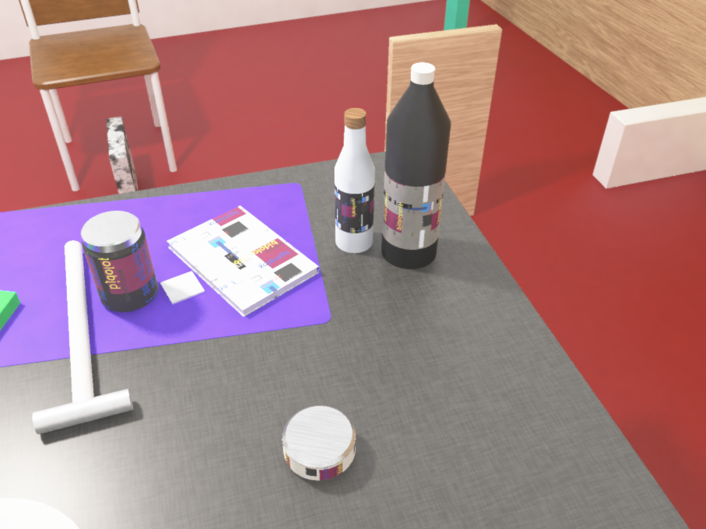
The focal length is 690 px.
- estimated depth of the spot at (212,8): 3790 millimetres
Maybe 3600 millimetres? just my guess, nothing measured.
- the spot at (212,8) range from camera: 3790 millimetres
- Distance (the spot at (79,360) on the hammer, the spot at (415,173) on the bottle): 504 millimetres
